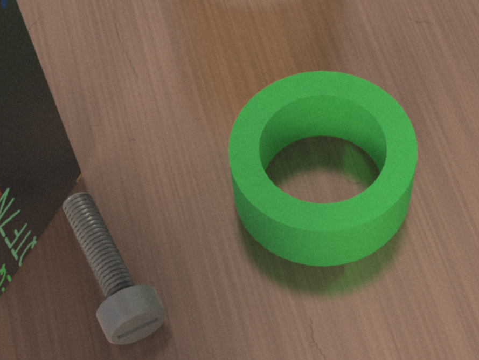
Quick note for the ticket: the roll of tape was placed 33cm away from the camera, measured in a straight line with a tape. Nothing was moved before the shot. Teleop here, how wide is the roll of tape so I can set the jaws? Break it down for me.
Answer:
Depth = 33.0 cm (given)
Endpoints: (230, 168), (415, 168)
Span in pixels = 415 - 230 = 185 px
Focal length: about 1040 px
True span = depth * span in pixels / focal length = 33.0 * 185 / 1040 = 5.9 cm
